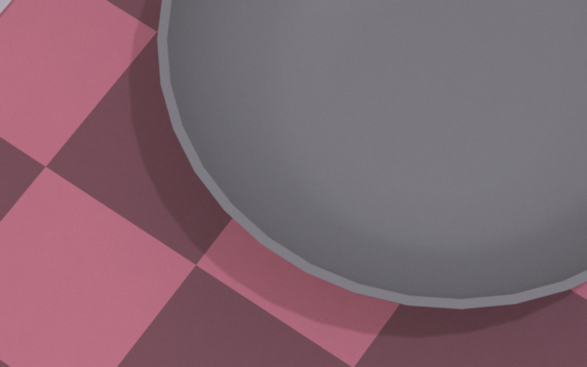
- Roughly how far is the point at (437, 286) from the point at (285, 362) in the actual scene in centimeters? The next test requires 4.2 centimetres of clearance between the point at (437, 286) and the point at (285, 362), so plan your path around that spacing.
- approx. 5.3 centimetres
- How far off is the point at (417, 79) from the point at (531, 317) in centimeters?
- approx. 8.7 centimetres
